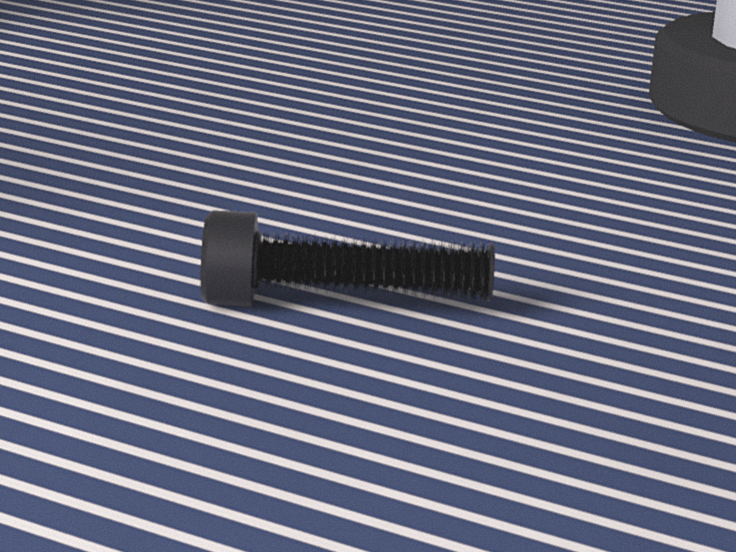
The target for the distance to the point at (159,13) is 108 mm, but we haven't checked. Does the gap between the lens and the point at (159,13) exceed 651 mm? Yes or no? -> Yes.
